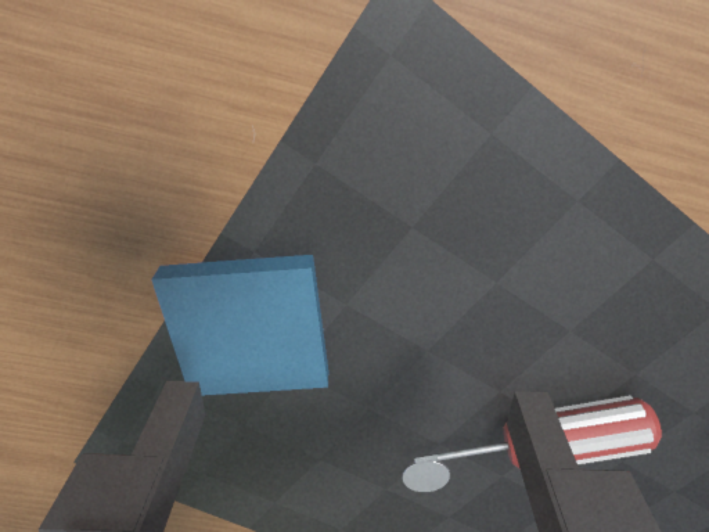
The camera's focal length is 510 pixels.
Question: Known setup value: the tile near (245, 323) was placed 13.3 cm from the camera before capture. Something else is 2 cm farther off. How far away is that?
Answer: 15.3 cm.

